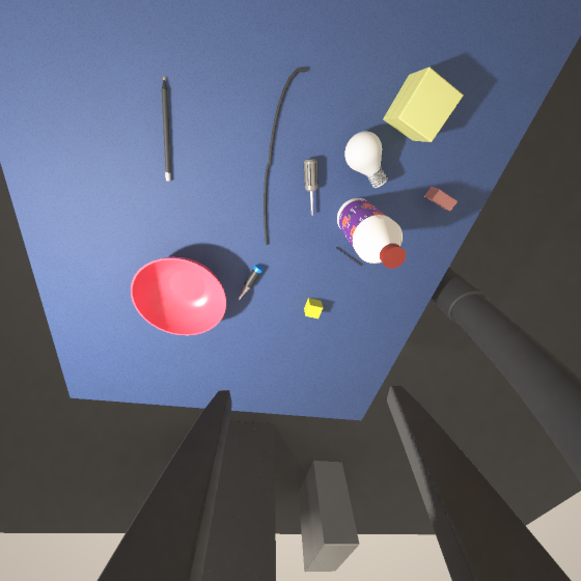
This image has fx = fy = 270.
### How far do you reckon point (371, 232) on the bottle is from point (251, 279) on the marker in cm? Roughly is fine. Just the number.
26

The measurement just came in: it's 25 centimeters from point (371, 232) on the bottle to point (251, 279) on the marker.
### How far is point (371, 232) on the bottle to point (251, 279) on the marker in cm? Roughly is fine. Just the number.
25

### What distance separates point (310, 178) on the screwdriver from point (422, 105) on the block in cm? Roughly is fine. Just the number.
17

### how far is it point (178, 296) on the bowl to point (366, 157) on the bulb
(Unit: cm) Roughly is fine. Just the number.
42

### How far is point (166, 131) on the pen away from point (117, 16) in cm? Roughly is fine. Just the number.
13

